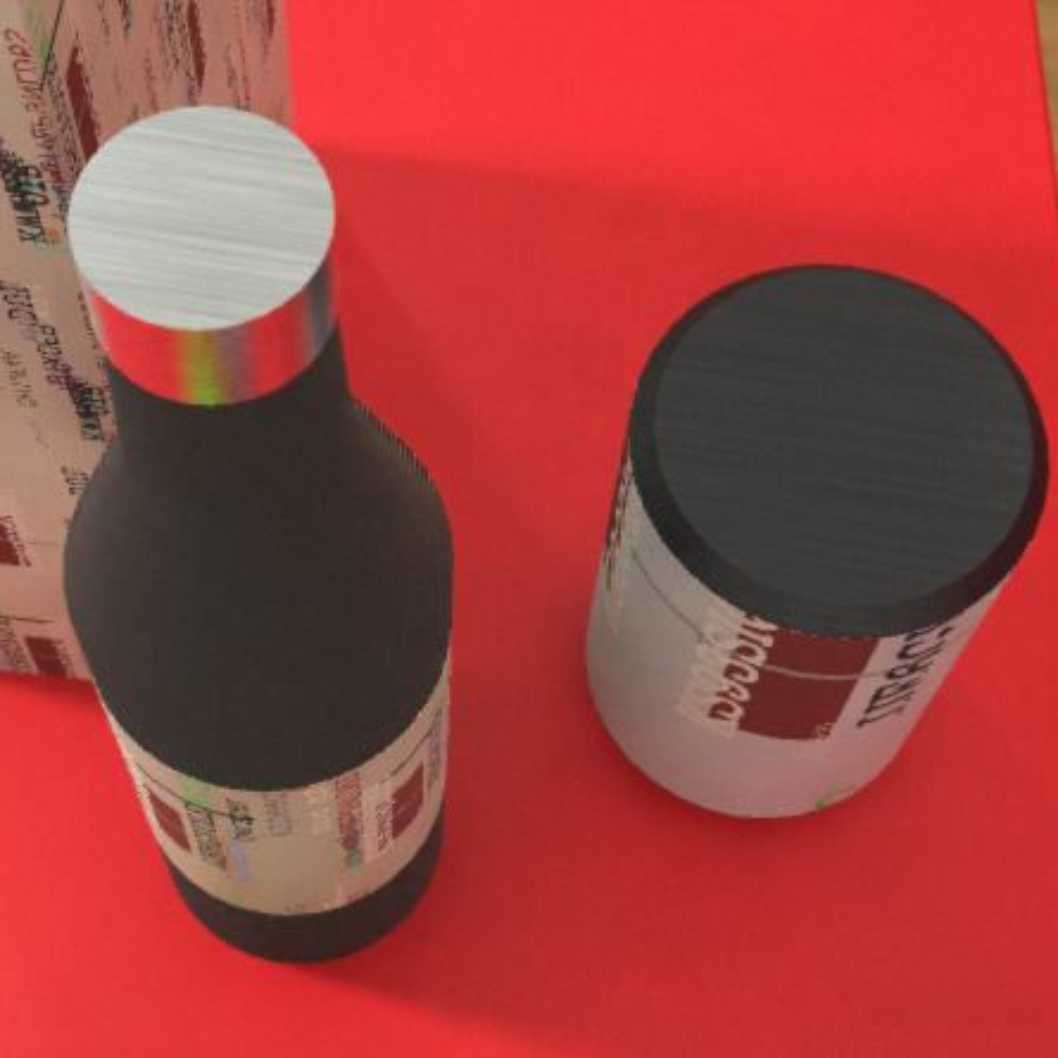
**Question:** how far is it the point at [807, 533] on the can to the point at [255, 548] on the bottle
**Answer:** 11.5cm

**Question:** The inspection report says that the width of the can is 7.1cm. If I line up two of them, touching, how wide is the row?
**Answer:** 14.2cm

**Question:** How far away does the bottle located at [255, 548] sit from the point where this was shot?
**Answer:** 27.6cm

